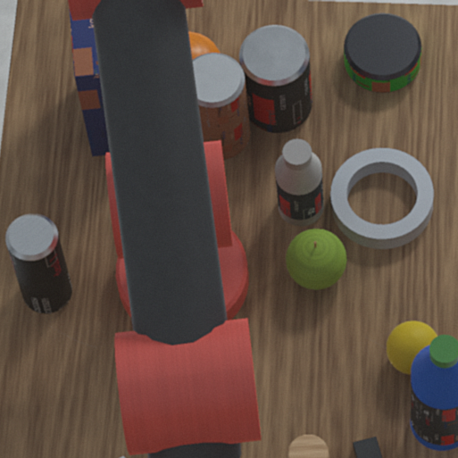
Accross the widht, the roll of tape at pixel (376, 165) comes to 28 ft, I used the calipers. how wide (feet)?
Roughly 0.4 ft. The 28 ft figure must have the wrong number or unit.
